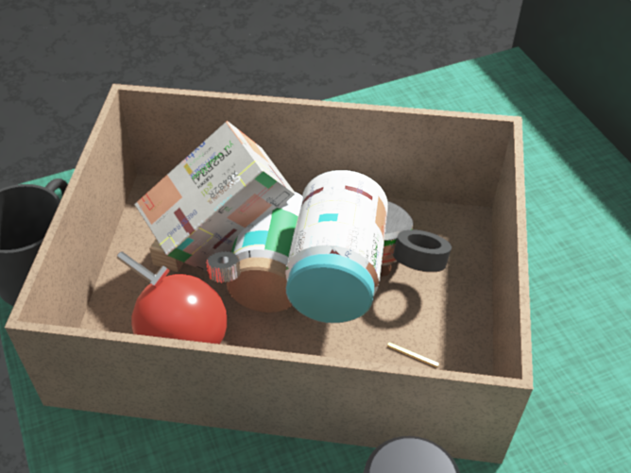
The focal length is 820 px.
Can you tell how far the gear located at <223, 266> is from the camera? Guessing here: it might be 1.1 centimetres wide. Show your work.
True size ≈ 2.8 cm
Endpoints: (207, 266), (239, 266)
Size in the image = 239 − 207 = 32 px
Depth = focal length × true size / size in the image = 820 × 2.8 / 32 = 71.8 cm
